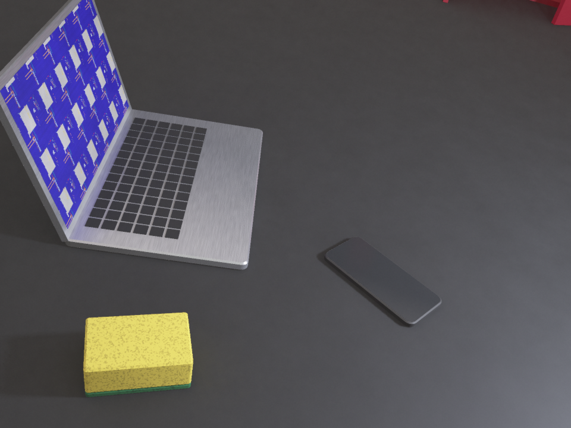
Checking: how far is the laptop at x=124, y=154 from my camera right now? About 826 mm
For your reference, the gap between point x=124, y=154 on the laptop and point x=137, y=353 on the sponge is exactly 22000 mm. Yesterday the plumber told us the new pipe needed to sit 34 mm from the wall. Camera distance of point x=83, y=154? About 739 mm
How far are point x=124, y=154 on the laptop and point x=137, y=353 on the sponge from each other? About 369 mm, going by the photo. Is 22000 mm a typo?
